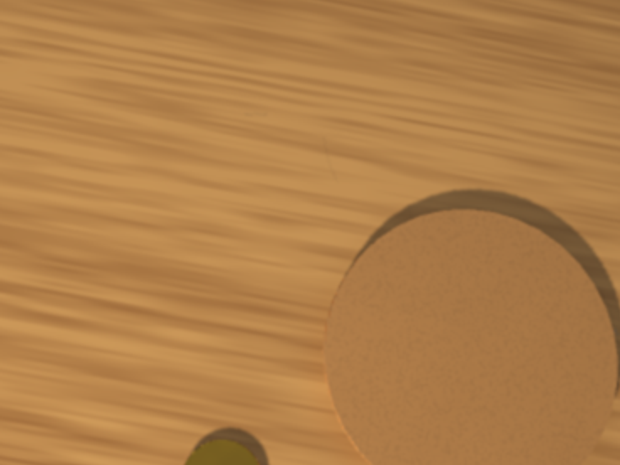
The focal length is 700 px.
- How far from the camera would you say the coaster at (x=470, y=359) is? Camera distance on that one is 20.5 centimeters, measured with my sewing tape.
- 20.5 centimeters
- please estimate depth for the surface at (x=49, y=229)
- 20.3 centimeters
